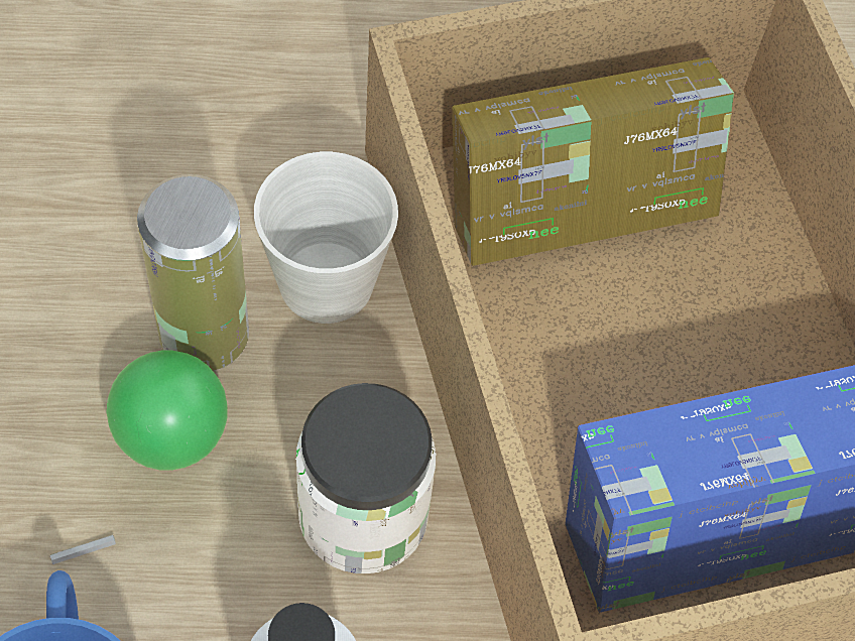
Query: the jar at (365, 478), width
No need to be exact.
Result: 7 centimetres.
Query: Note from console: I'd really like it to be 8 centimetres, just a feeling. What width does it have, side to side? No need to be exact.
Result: 7 centimetres.
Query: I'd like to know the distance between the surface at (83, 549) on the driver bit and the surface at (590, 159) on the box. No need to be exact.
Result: 36 centimetres.
